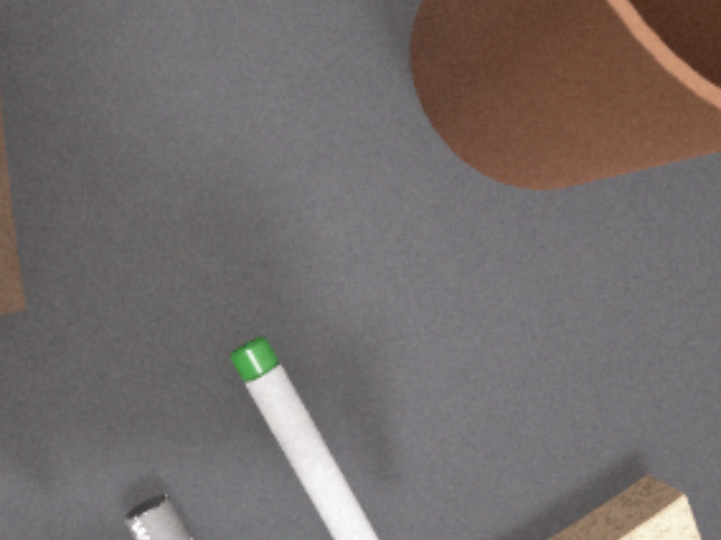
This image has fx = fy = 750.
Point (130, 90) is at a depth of 197 mm.
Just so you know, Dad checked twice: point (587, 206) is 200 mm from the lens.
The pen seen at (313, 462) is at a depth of 179 mm.
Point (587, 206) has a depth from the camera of 200 mm.
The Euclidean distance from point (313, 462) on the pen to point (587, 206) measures 101 mm.
